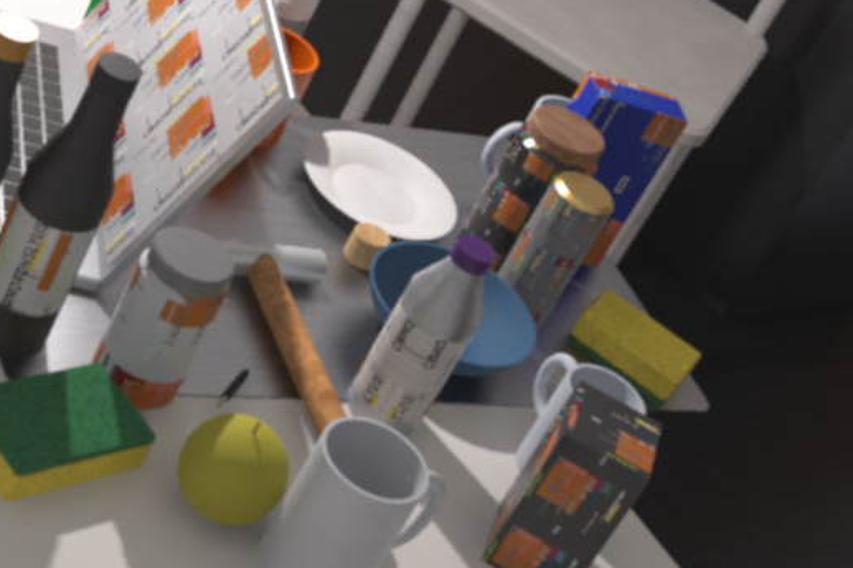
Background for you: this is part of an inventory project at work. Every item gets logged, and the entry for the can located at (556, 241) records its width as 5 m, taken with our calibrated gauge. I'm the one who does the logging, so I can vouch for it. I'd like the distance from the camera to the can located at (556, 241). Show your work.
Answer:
5 m can't be right, so I'll go by the picture.
Real span ≈ 5.2 cm
Opposite edges: (525, 228), (580, 262)
Span in the image = sqrt((580 - 525)^2 + (262 - 228)^2) = 65 px
Focal length ≈ 2030 px
Distance = focal length * real span / span in the image = 2030 * 5.2 / 65 = 162.4 cm
